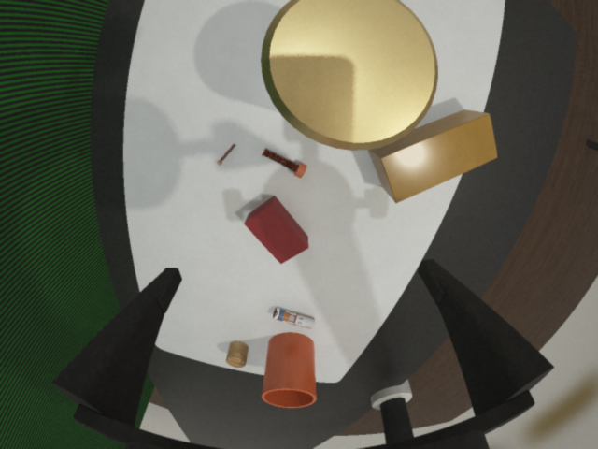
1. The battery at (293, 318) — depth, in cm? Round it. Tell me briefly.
Depth: 28cm.
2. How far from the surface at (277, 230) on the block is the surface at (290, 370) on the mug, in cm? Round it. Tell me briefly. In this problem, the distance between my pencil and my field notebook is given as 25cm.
About 17cm.
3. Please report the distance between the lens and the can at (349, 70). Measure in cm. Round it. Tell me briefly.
It's 8cm away.
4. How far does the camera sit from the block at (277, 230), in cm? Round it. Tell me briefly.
Depth: 21cm.
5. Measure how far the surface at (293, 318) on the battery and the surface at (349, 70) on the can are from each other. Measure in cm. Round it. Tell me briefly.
Close to 26cm.
